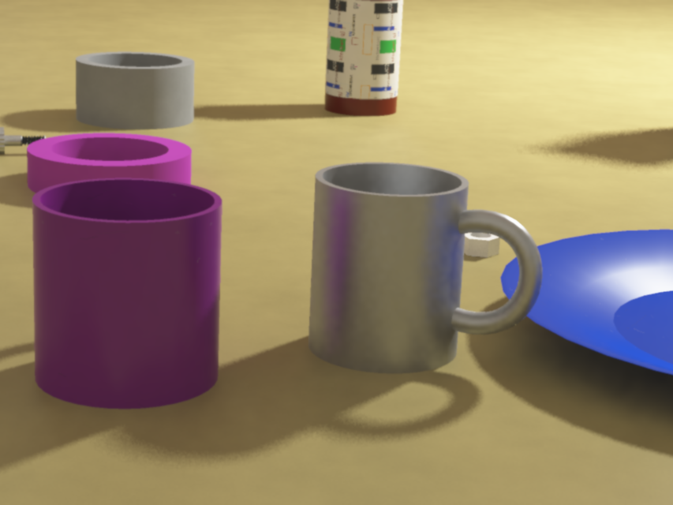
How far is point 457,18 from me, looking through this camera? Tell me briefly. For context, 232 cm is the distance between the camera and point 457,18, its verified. Based on your figure, 232 cm.
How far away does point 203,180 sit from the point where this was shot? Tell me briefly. 108.5 cm from the camera.
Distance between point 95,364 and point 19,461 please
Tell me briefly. 6.8 cm
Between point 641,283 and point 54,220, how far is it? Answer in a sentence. It comes to 37.8 cm.
